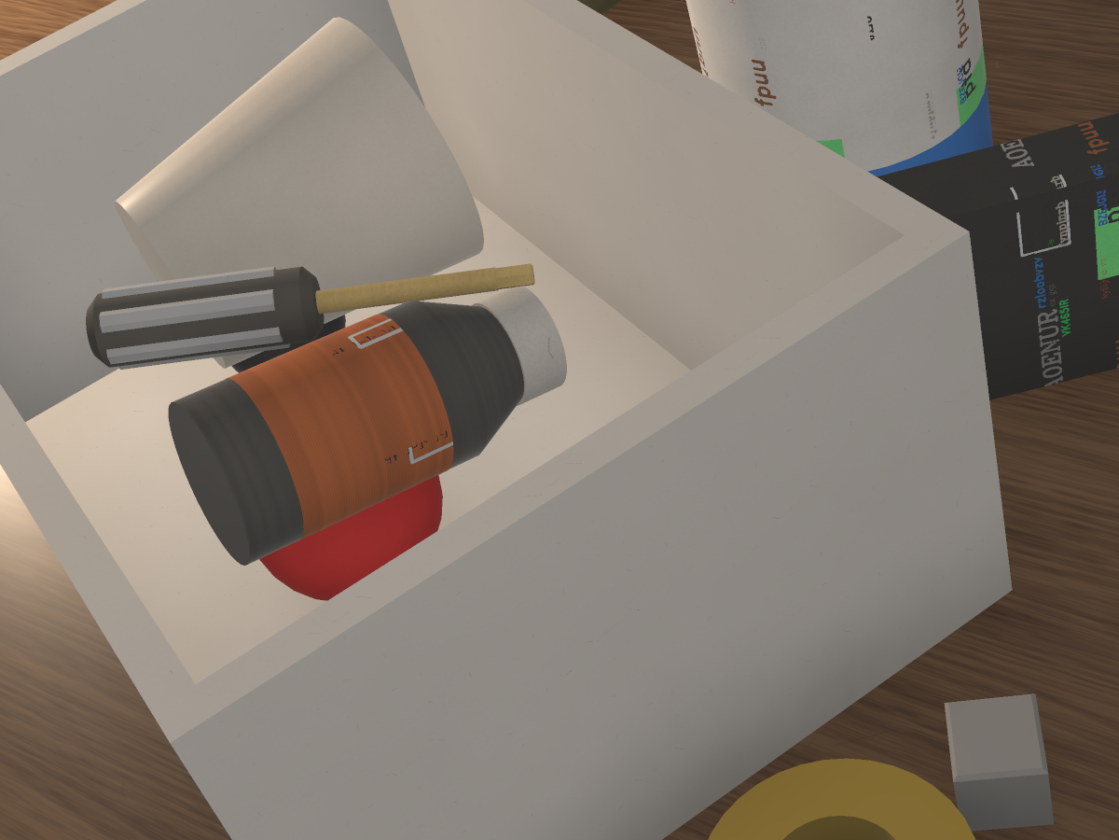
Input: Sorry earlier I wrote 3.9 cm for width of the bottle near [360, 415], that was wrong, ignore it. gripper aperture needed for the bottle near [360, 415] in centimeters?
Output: 4.4 cm.
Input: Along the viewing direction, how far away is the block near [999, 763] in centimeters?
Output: 41.1 cm.
